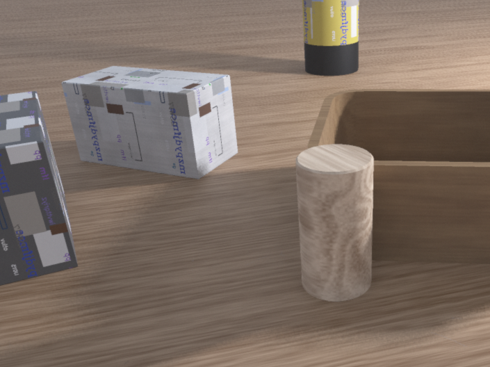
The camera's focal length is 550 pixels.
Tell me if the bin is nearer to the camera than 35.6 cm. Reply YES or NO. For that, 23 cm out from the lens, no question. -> YES.
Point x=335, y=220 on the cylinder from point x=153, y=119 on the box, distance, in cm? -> 17.3
